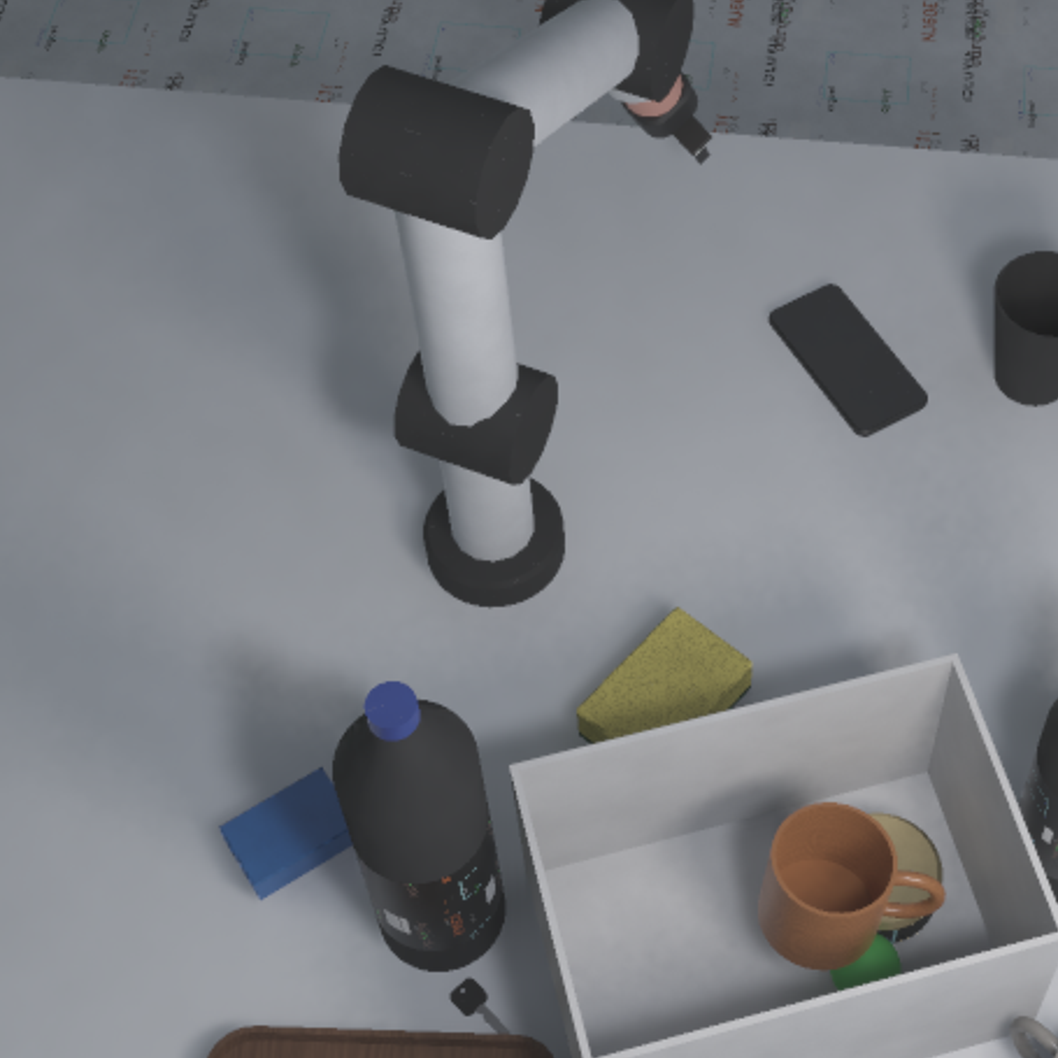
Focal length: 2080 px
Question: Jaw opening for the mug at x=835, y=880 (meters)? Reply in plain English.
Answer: The mug at x=835, y=880 measures 0.1 m across.

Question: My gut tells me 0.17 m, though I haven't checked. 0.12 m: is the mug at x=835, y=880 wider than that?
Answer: no

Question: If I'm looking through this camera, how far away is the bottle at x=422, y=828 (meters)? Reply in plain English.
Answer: The camera sees the bottle at x=422, y=828 at a depth of 1.22 m.

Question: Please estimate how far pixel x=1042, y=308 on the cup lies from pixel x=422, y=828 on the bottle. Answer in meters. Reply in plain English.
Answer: Measured point to point, pixel x=1042, y=308 on the cup and pixel x=422, y=828 on the bottle are 0.72 m apart.

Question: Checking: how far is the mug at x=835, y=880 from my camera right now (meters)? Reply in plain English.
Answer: The depth of the mug at x=835, y=880 is 1.4 m.

